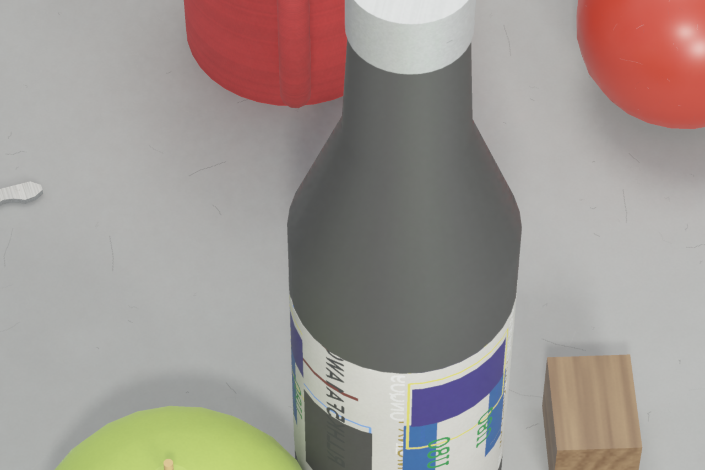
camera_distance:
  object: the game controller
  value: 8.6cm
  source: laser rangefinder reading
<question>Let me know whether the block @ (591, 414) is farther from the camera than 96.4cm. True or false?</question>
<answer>False</answer>
